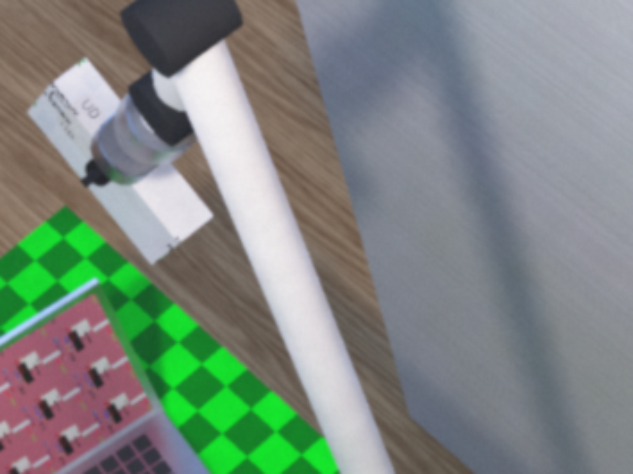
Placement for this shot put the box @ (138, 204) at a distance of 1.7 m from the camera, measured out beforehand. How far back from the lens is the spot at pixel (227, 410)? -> 1.9 m.
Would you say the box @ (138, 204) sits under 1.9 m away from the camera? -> Yes.
